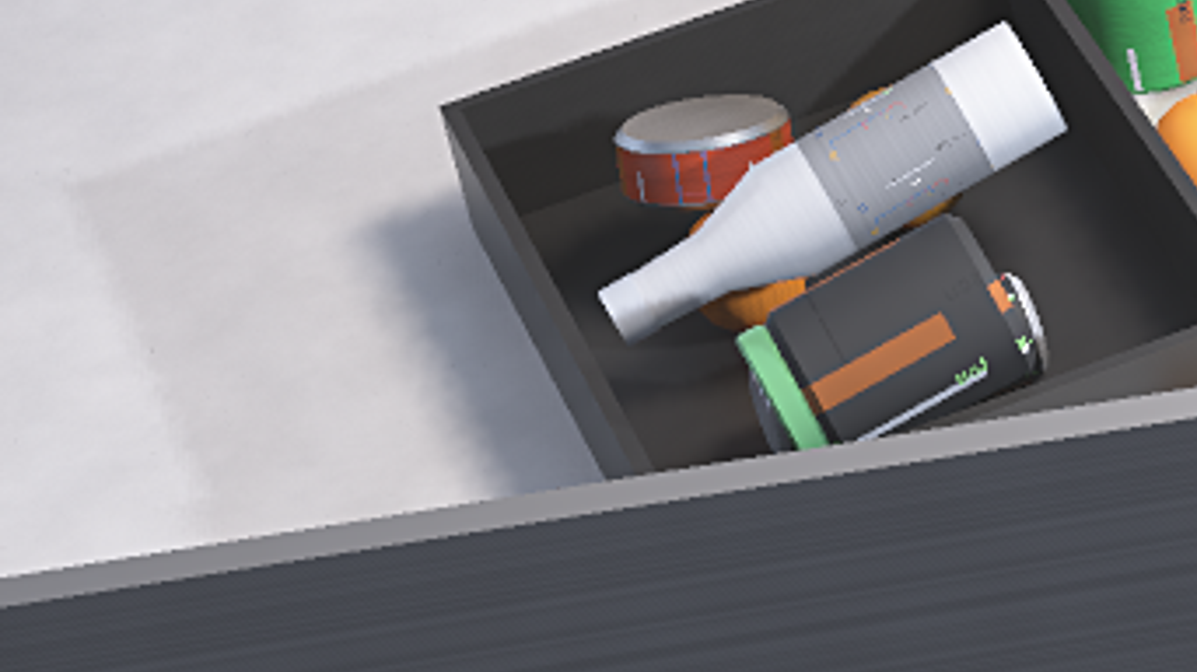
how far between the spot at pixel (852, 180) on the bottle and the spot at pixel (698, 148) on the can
The distance is about 0.1 m.

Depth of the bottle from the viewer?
The camera is 3.36 m from the bottle.

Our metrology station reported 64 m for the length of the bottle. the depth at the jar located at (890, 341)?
About 3.23 m from the camera.

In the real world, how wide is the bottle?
Approximately 0.06 m.

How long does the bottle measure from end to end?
That 64 m doesn't fit this picture. I'd estimate 0.23 m.

